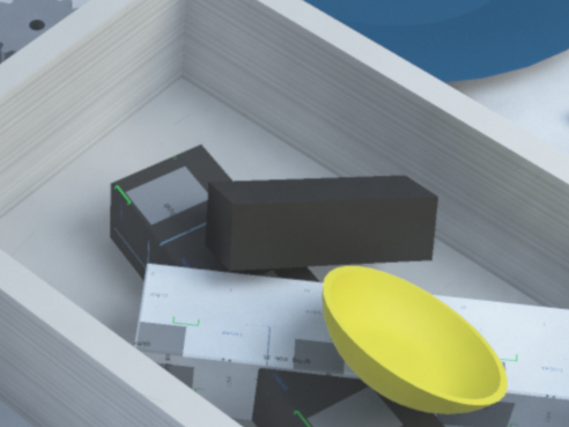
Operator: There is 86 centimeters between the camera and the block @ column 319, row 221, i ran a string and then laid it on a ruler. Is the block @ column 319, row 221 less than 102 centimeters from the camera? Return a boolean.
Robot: True
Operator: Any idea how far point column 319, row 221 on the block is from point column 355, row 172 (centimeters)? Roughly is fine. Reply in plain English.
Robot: 13 centimeters
